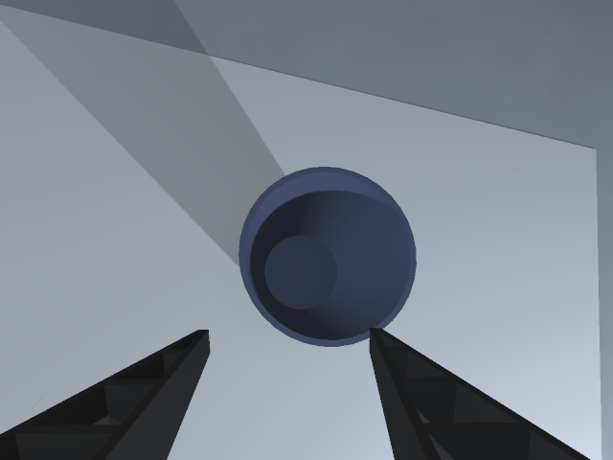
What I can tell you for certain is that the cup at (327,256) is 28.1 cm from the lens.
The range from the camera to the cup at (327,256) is 28.1 cm.
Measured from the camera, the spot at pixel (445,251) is 30.1 cm away.
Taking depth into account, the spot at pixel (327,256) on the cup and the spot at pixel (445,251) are 10.1 cm apart.
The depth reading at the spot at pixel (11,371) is 23.8 cm.
